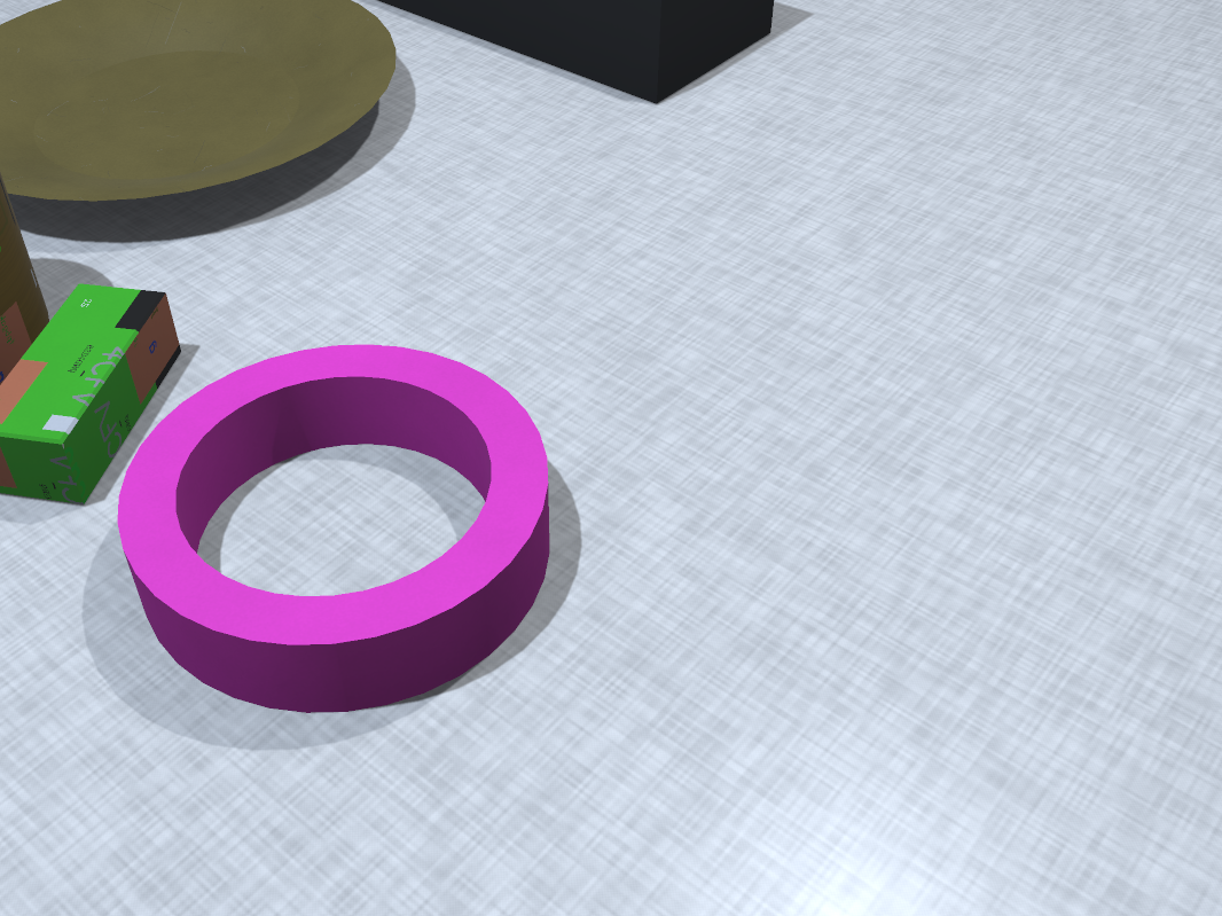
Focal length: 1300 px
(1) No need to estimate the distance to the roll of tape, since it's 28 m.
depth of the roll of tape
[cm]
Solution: That 28 m doesn't fit this picture. I'd estimate 27.8 cm.
